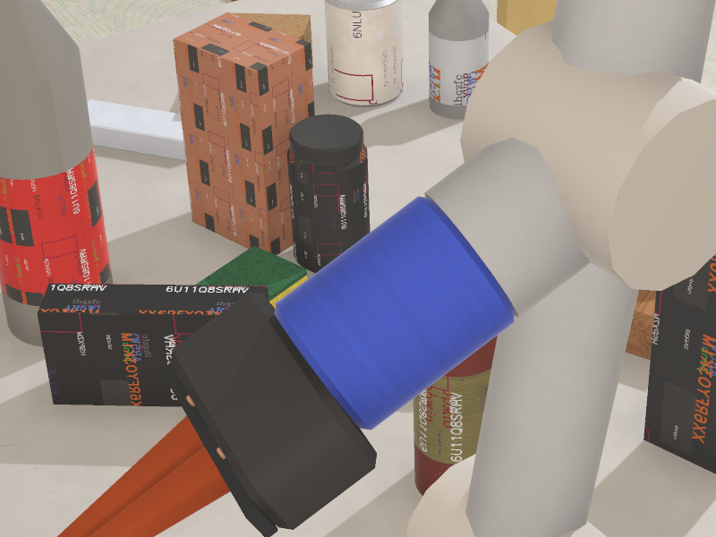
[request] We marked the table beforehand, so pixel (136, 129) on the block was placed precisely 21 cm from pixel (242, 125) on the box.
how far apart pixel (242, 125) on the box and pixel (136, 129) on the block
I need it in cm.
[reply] 21 cm.
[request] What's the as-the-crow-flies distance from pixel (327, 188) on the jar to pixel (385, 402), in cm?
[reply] Roughly 60.5 cm.
